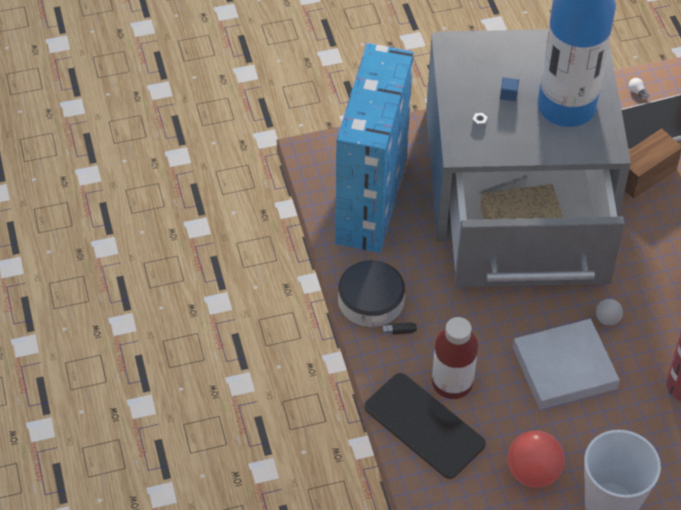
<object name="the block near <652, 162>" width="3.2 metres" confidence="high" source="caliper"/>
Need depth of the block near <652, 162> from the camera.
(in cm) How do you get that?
3.2 metres can't be right, so I'll go by the picture.
Real size ≈ 5.9 cm
Opposite edges: (637, 144), (660, 179)
Size in the image = √((660 - 637)² + (179 - 144)²) = 42 px
Focal length ≈ 1720 px
Depth = focal length × real size / size in the image = 1720 × 5.9 / 42 = 241.6 cm
